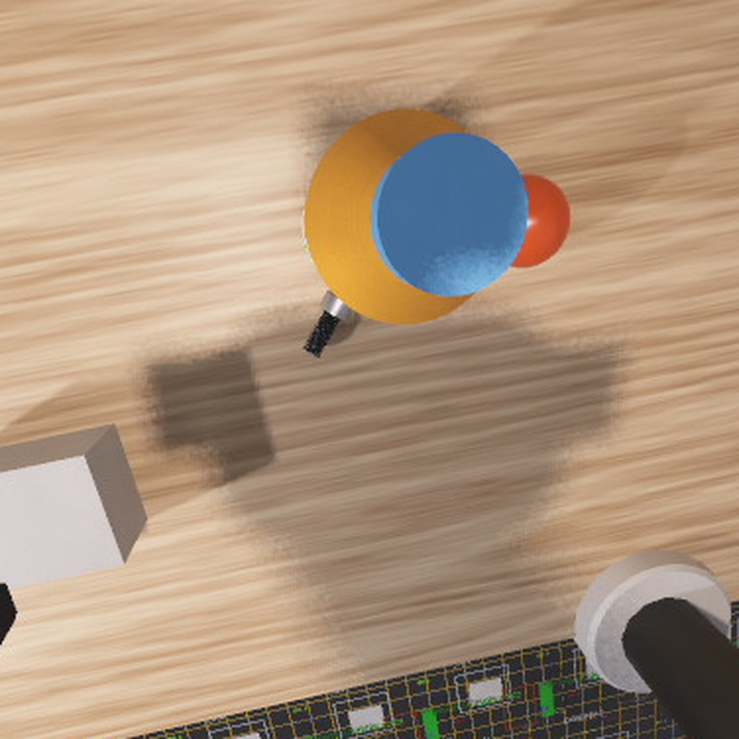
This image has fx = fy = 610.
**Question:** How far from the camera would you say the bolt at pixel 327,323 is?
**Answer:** 290 mm

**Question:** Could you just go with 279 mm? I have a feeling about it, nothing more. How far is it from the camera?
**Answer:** 290 mm

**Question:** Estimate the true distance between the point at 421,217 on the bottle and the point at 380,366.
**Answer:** 190 mm

